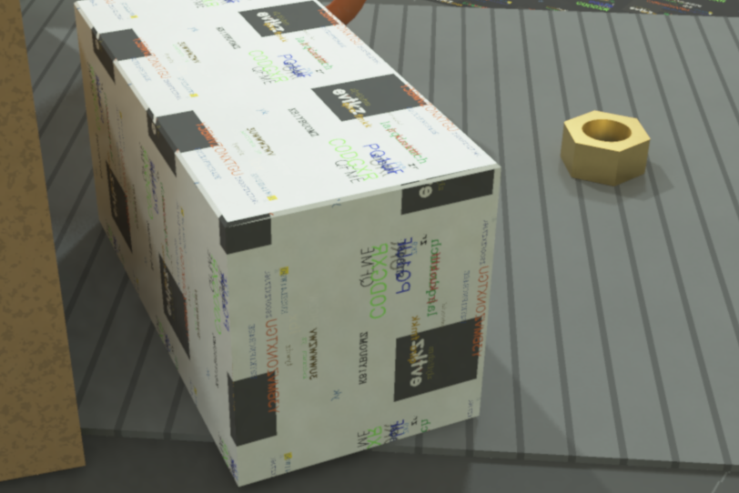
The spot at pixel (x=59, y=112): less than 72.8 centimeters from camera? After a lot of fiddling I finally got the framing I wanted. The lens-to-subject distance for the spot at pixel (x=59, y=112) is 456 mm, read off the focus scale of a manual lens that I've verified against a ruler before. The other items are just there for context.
Yep.
